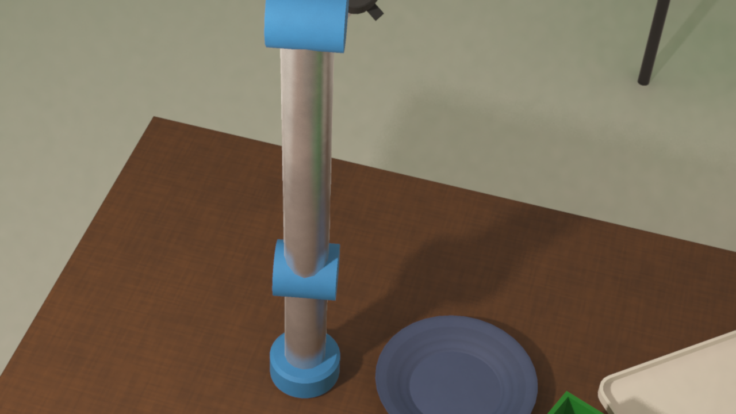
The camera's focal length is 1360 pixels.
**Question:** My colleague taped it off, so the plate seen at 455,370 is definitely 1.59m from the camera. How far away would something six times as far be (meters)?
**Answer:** 9.54m

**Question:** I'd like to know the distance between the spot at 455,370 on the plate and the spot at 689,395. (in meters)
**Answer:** Around 0.27m

